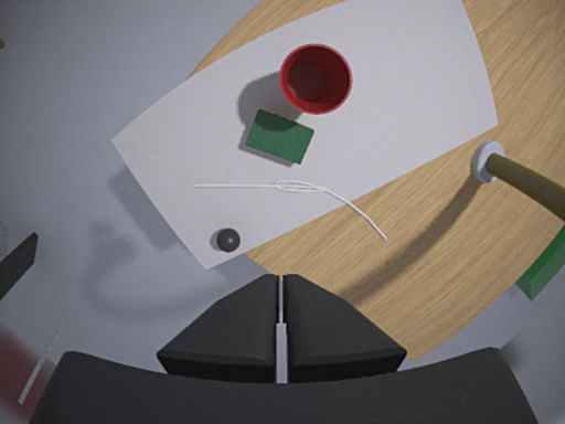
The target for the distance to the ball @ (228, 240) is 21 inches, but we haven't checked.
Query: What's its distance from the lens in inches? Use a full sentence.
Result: The ball @ (228, 240) has a depth from the camera of 16.4 inches.
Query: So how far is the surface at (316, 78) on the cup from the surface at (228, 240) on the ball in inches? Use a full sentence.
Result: The 3D distance between the surface at (316, 78) on the cup and the surface at (228, 240) on the ball comes to 11.4 inches.
